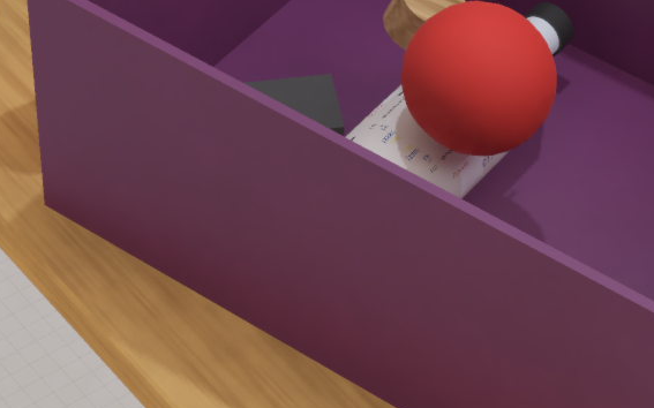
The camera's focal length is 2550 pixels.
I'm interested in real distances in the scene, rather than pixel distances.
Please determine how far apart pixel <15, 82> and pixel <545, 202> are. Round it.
0.3 metres.
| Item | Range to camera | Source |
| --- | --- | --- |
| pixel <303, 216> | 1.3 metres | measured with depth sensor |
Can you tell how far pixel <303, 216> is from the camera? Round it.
1.3 metres.
